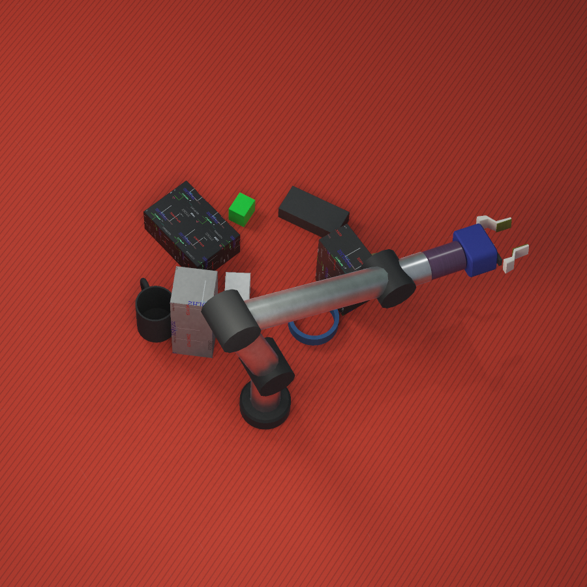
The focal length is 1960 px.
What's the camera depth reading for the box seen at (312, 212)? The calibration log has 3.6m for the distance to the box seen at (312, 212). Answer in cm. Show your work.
Distance = 360.0 cm (given)
So the depth is 360.0 cm.
